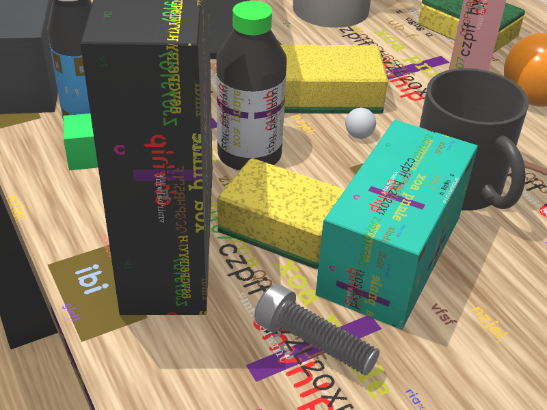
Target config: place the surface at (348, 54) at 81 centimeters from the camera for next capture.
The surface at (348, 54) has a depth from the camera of 74 centimeters.
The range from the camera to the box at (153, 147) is 45 centimeters.
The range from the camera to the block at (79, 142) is 64 centimeters.
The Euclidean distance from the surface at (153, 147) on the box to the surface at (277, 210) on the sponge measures 15 centimeters.
